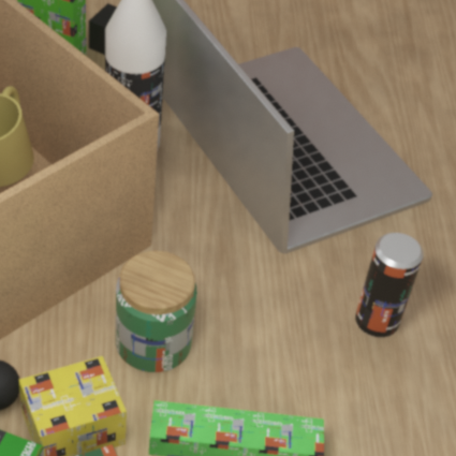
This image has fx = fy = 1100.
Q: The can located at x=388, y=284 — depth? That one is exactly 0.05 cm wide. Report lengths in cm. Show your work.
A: 0.05 cm can't be right, so I'll go by the picture.
True size ≈ 5.2 cm
Opposite edges: (365, 277), (410, 292)
Size in the image = √((410 − 365)² + (292 − 277)²) = 47 px
Distance from the camera = focal length × true size / size in the image = 1100 × 5.2 / 47 = 121.7 cm
